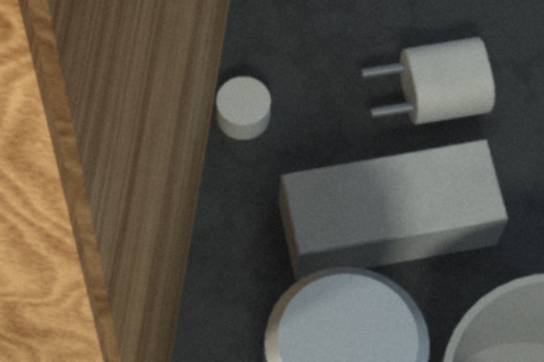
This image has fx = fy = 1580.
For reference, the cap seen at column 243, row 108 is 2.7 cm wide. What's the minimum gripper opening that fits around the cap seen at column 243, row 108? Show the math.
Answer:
Actual size = 2.7 cm (as stated)
Answer: 2.7 cm
